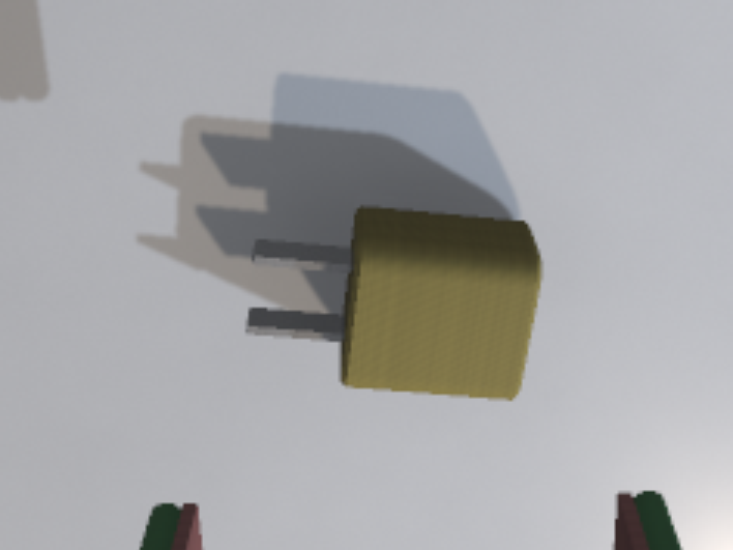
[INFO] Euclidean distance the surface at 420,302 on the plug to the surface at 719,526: 3.5 inches
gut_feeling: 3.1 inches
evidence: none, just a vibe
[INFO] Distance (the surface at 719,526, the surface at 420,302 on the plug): 3.5 inches
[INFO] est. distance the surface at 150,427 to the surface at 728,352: 4.2 inches
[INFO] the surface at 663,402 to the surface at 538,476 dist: 1.1 inches
